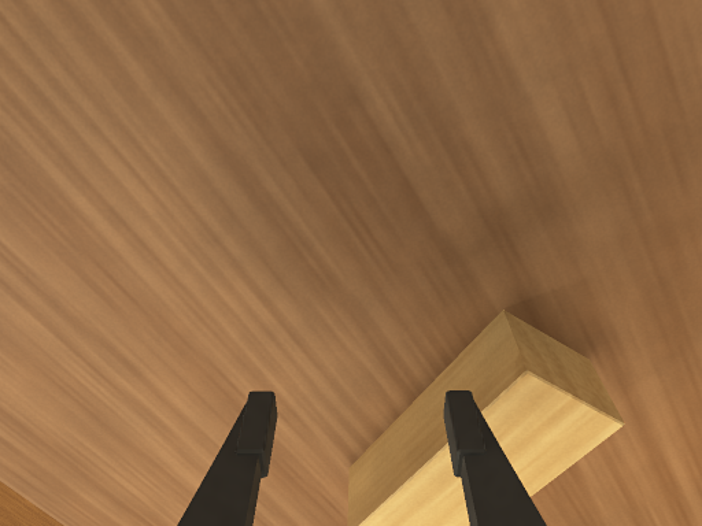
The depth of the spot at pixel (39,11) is 4.3 inches.
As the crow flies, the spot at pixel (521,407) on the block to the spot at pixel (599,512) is 3.7 inches.
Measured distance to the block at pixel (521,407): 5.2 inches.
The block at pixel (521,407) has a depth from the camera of 5.2 inches.
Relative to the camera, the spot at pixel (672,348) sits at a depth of 6.1 inches.
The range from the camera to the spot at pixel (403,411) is 6.7 inches.
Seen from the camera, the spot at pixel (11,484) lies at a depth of 7.5 inches.
